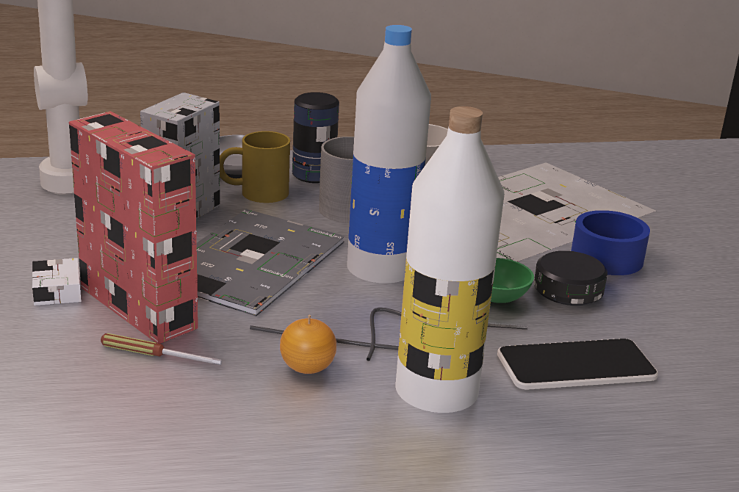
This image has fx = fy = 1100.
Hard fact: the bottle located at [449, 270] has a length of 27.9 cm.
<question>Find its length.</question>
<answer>It's 27.9 cm.</answer>
